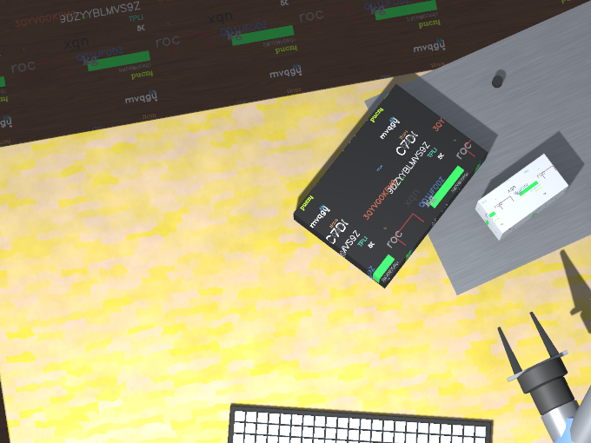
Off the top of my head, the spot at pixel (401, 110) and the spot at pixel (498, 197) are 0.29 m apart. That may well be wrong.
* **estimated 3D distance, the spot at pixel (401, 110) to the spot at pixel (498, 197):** 0.22 m
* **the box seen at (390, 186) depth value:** 3.31 m
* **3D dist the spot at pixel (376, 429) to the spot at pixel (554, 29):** 0.76 m
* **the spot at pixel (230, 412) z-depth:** 3.28 m
